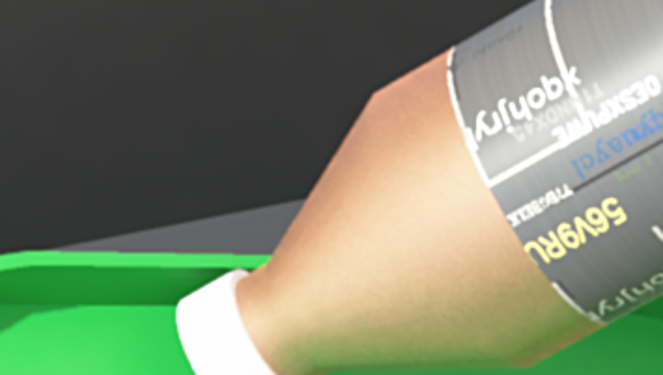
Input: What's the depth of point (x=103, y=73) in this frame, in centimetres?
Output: 97.8 cm
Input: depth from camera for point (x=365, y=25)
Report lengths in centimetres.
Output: 99.4 cm
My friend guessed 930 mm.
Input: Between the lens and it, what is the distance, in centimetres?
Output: 99.4 cm
